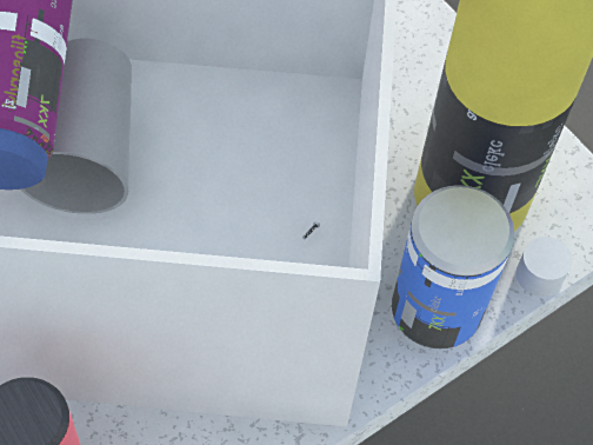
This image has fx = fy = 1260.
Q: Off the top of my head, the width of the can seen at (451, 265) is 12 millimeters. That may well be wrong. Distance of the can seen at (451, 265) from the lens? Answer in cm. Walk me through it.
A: True size ≈ 6.3 cm
Endpoints: (404, 248), (495, 285)
Size in the image = √((495 - 404)² + (285 - 248)²) = 98 px
Depth = focal length × true size / size in the image = 1260 × 6.3 / 98 = 81.0 cm
